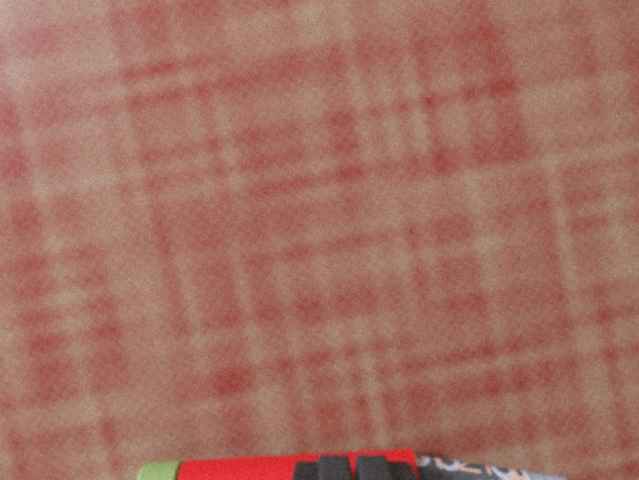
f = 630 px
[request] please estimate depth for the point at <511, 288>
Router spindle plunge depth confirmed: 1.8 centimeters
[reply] 13.7 centimeters
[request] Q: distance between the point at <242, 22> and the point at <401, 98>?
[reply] 3.7 centimeters
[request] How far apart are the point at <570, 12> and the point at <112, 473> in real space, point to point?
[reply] 14.1 centimeters
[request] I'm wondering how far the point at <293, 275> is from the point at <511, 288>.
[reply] 4.8 centimeters
